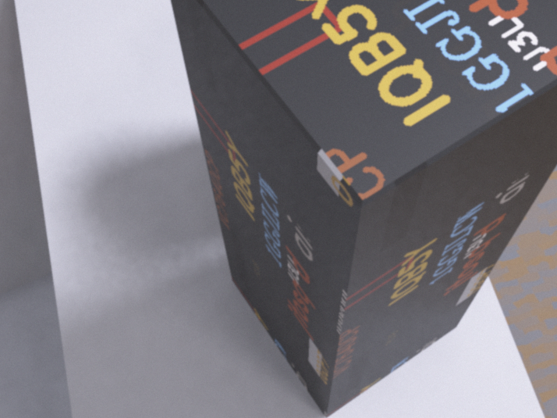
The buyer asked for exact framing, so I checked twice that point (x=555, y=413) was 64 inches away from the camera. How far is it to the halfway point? 32 inches
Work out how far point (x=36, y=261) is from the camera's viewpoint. approximately 35.4 inches
